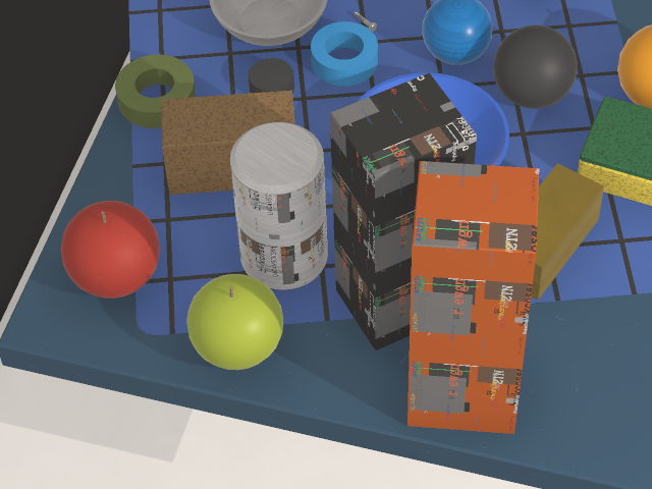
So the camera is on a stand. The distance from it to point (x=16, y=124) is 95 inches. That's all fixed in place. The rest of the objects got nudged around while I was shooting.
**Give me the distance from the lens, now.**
95 inches.

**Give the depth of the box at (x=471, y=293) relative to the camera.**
Around 50.7 inches.

